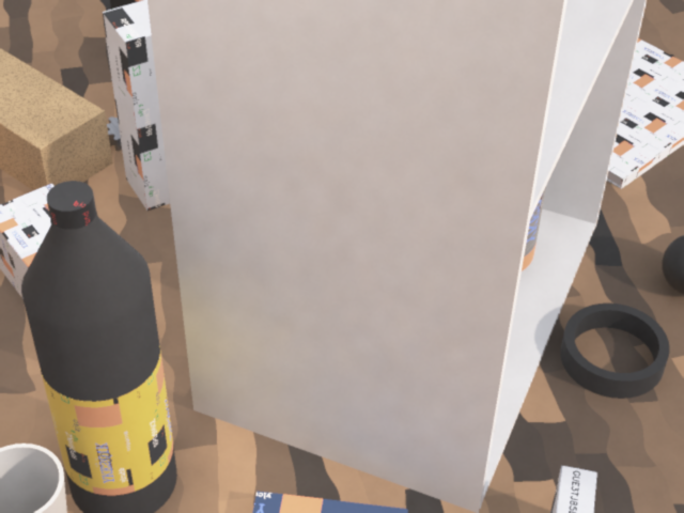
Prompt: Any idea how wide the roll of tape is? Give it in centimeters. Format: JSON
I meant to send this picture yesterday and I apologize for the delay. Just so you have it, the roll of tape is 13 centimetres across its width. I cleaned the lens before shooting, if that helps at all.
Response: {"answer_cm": 13}

